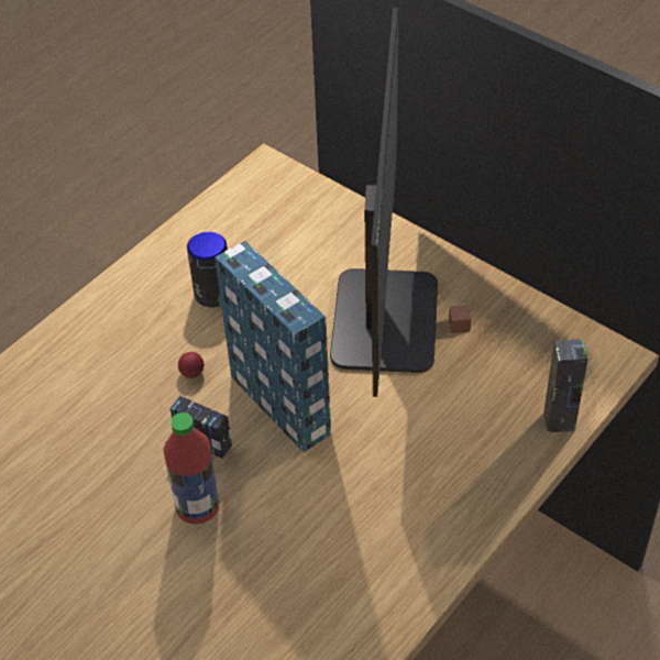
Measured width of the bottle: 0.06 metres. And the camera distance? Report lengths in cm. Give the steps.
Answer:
Physical size ≈ 6.0 cm, as given
Edge pixels: (167, 472), (212, 464)
Apparent size = sqrt((212 - 167)^2 + (472 - 464)^2) = 46 px
Focal length ≈ 1340 px
Depth = focal length * physical size / apparent size = 1340 * 6.0 / 46 = 174.8 cm
